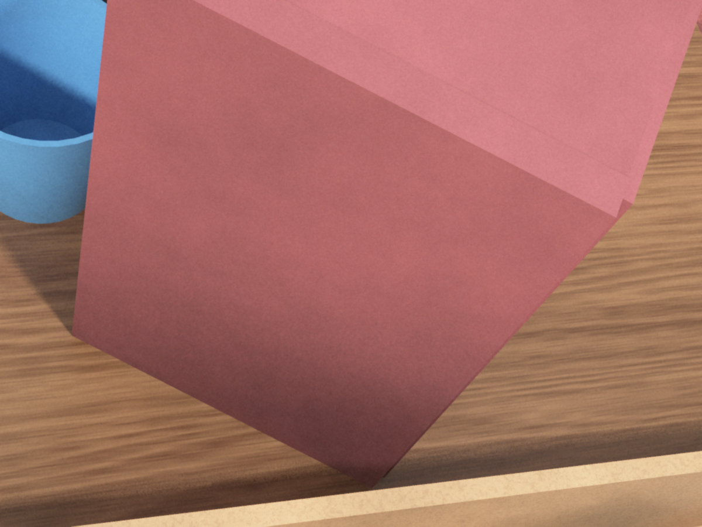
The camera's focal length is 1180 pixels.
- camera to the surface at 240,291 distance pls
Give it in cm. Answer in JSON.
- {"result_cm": 46.9}
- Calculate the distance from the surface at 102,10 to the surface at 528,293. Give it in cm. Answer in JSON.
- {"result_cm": 27.1}
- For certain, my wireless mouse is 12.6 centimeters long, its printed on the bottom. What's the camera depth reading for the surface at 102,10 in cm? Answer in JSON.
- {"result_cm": 55.2}
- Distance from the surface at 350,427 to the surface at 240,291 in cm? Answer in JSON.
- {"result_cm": 9.8}
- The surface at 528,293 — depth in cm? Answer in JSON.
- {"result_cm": 39.1}
